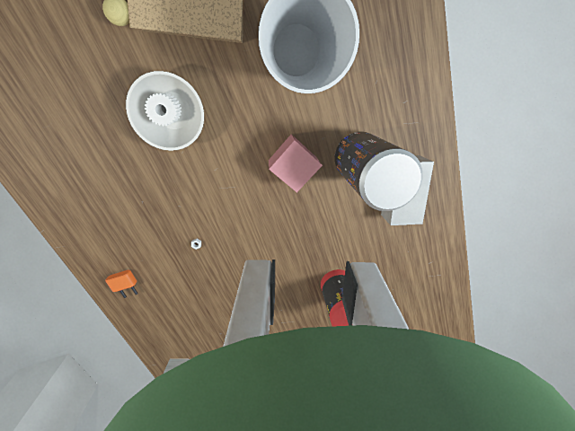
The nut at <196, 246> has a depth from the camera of 445 mm.
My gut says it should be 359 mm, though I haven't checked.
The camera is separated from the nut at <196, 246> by 445 mm.
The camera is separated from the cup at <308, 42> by 348 mm.
